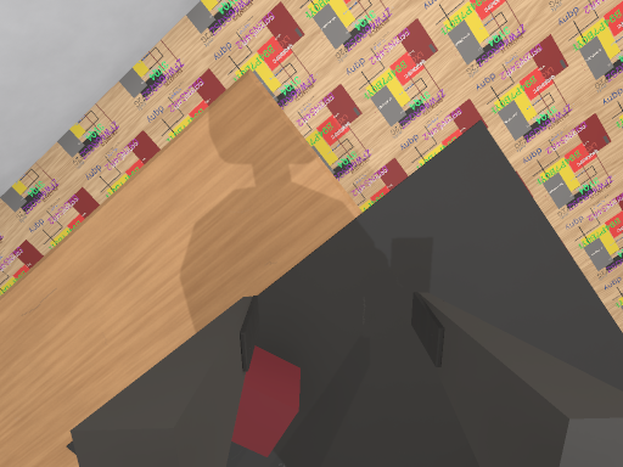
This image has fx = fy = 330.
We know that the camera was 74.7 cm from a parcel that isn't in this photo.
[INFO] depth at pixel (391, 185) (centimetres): 75.3
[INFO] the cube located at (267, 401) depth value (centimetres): 14.2
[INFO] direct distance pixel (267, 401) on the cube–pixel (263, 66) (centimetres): 69.6
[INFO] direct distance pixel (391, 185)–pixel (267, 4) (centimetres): 44.9
